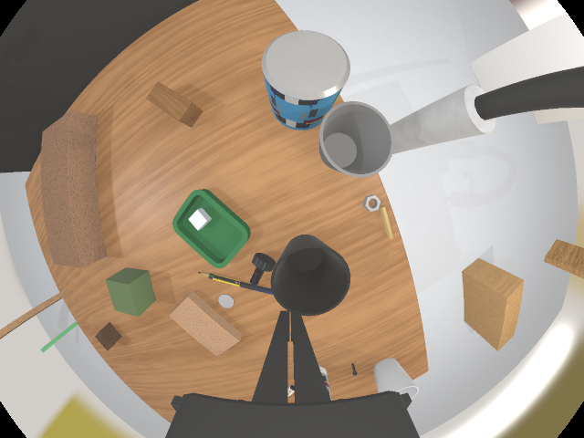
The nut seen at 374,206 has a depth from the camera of 26.4 centimeters.
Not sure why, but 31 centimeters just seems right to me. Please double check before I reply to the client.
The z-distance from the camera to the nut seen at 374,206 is 26.4 centimeters.
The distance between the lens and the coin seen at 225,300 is 28.8 centimeters.
